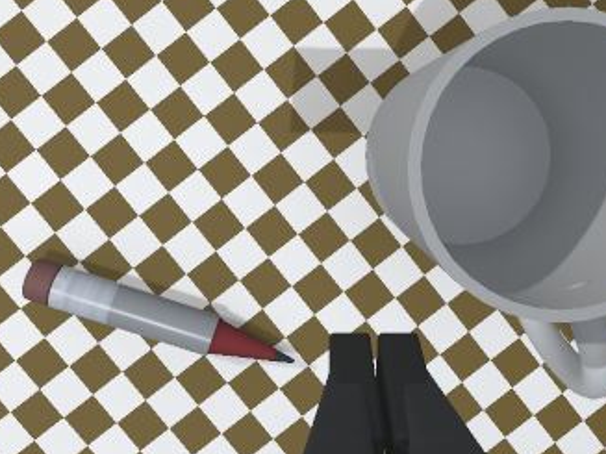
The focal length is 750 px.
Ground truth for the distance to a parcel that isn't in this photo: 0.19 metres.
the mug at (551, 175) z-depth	0.27 metres
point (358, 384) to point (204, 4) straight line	0.21 metres
